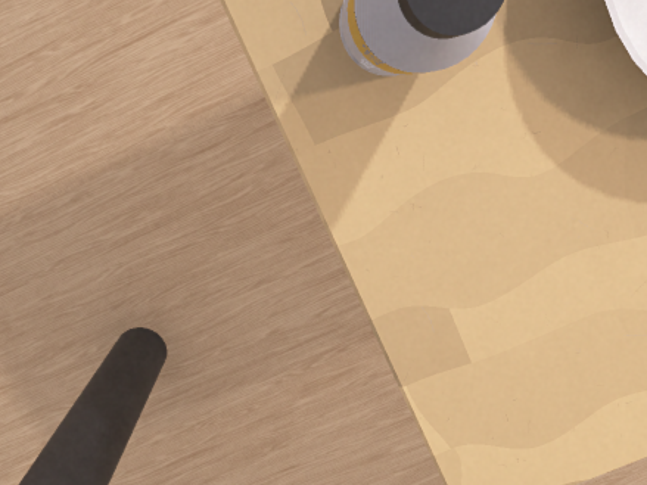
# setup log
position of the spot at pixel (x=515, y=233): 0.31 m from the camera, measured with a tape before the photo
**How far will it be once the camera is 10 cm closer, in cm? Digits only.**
21

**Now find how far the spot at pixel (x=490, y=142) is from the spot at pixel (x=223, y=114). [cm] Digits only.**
68.6

